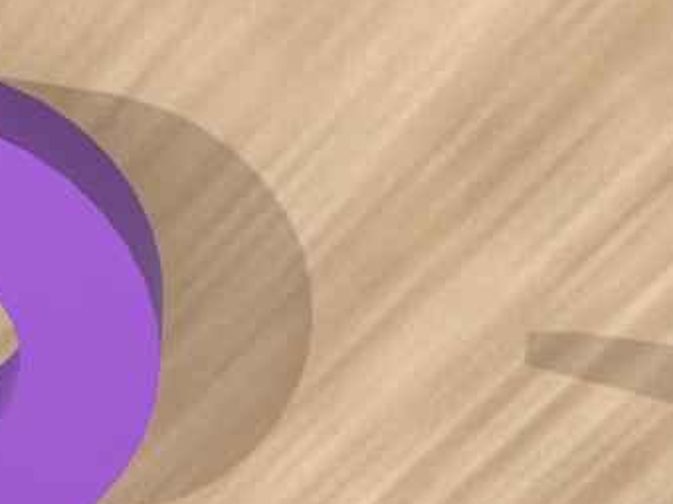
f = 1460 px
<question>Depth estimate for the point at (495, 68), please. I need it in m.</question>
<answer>0.202 m</answer>
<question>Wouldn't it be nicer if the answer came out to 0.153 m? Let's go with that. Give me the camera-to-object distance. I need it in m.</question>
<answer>0.202 m</answer>
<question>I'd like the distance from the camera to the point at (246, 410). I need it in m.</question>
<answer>0.222 m</answer>
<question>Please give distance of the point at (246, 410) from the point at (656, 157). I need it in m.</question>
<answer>0.07 m</answer>
